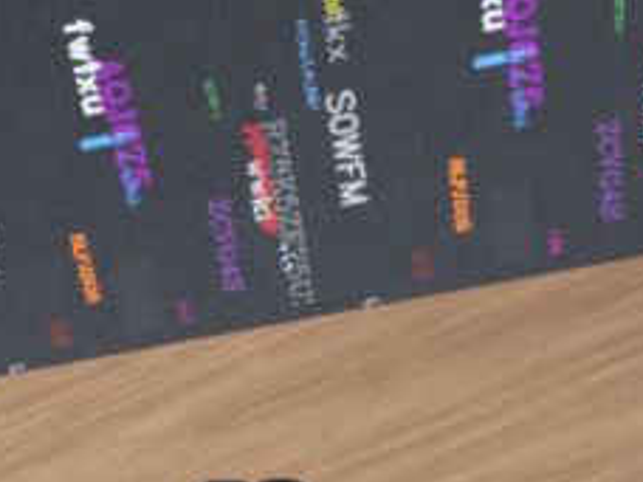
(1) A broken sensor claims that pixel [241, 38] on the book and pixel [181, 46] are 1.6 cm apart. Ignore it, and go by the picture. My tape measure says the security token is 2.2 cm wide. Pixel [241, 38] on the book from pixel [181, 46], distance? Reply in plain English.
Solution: Measured point to point, pixel [241, 38] on the book and pixel [181, 46] are 1.3 cm apart.
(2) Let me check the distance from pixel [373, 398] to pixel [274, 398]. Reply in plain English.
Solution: The straight-line distance between pixel [373, 398] and pixel [274, 398] is 2.7 cm.
